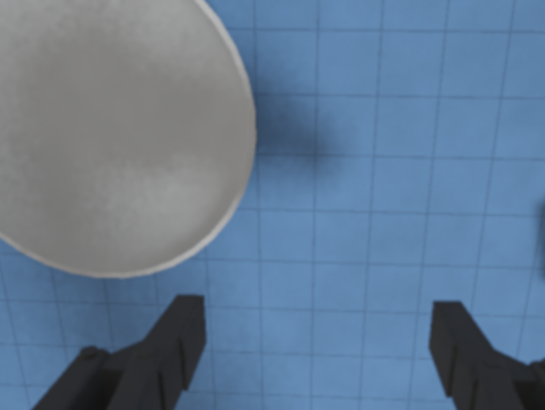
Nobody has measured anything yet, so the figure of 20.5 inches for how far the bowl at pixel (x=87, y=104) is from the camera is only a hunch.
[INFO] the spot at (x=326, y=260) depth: 11.6 inches
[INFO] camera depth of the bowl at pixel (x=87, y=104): 11 inches
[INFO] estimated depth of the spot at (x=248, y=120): 9.4 inches
